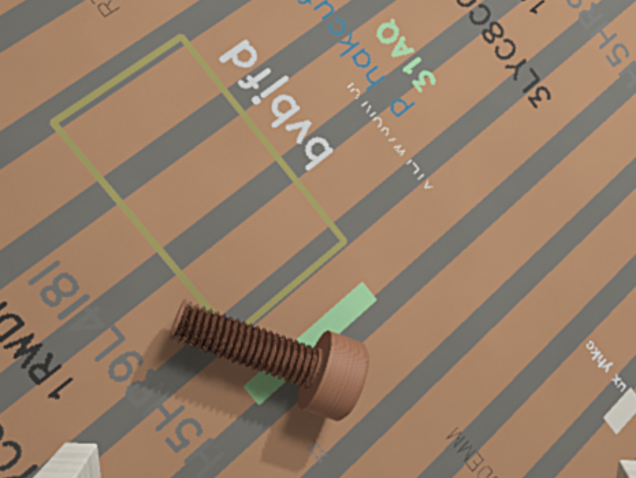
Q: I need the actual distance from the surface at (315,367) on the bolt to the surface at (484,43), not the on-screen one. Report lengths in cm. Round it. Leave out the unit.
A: 16
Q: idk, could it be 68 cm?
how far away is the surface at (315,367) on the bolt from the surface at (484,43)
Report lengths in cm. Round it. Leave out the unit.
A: 16
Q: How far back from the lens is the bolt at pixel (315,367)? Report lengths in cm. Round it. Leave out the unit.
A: 24
